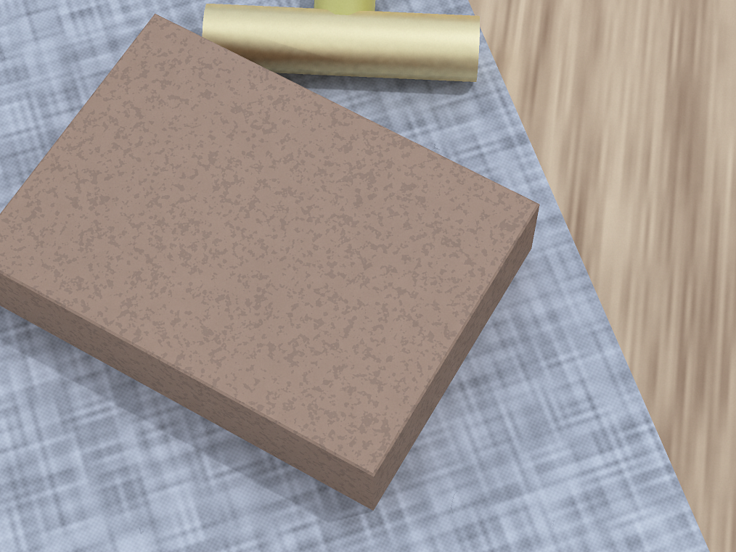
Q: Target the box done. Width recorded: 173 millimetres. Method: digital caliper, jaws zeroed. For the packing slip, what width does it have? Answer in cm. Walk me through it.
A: Actual size ~ 17.3 cm (your figure)
So the width is 17.3 cm.
